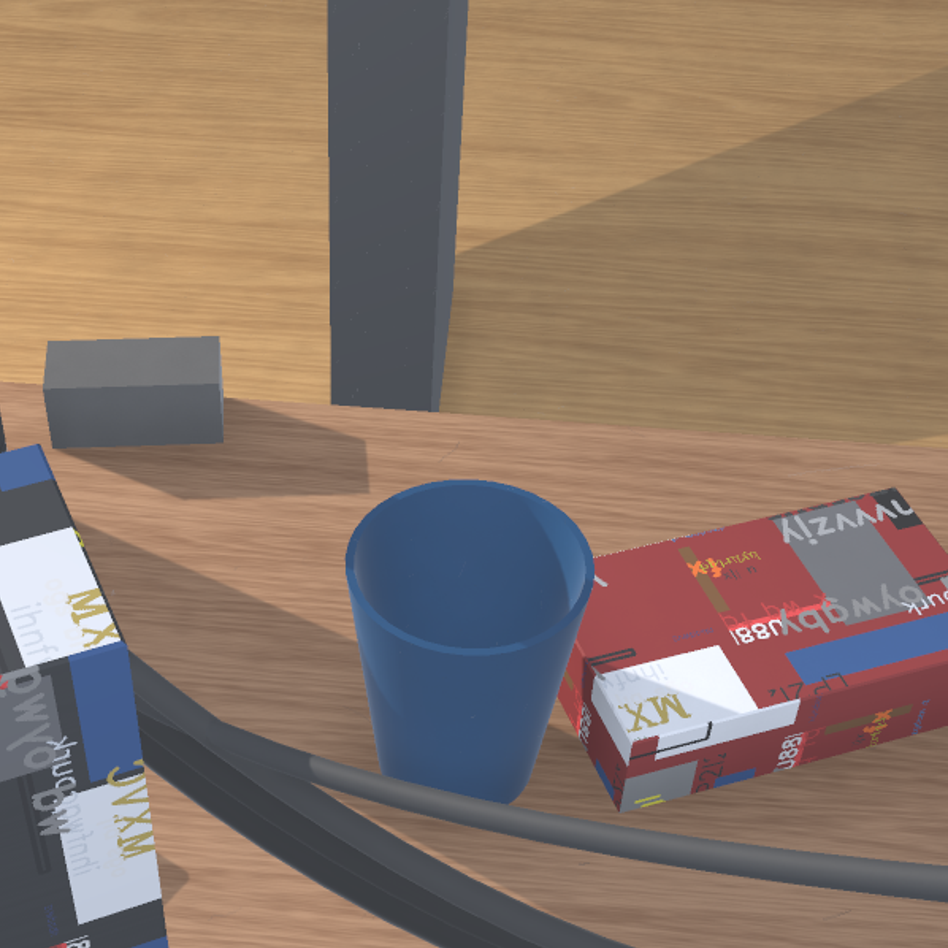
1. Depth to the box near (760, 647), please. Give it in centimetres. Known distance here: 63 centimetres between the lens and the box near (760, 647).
63 cm
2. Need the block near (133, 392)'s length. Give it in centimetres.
7.4 cm
